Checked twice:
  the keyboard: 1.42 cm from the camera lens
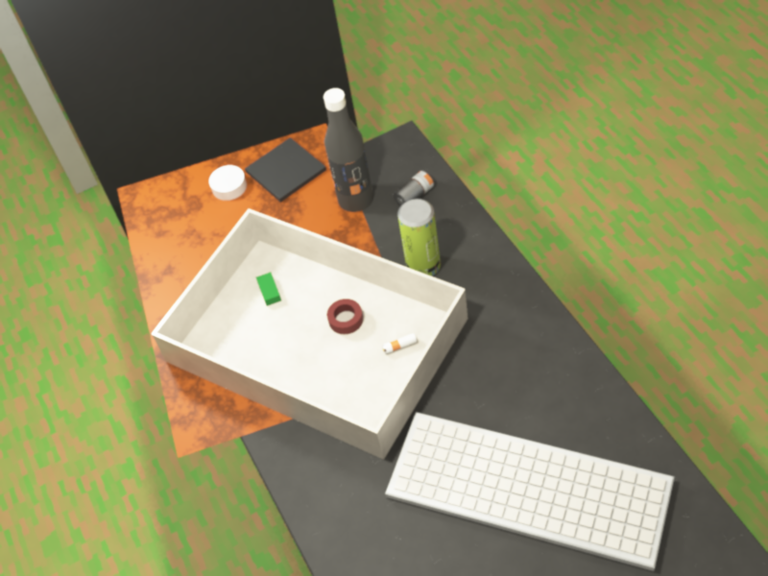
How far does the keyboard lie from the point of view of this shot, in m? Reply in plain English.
It looks closer to 1.42 meters, so I'd double-check that 1.42 cm.
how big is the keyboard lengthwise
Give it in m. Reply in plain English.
close to 0.36 meters
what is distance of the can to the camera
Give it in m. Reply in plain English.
Looks like 1.58 meters.
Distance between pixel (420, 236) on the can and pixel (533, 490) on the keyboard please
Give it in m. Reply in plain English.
It comes to 0.4 meters.
